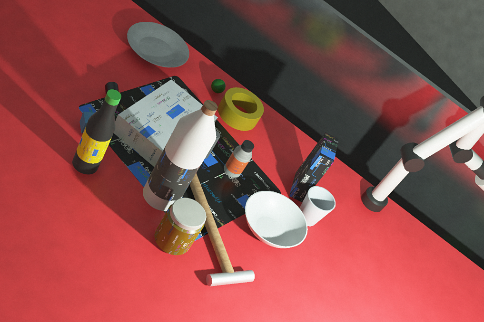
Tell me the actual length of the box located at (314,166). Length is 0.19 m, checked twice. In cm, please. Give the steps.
Actual size = 19.0 cm (as stated)
No estimate is needed, so the answer is 19.0 cm.
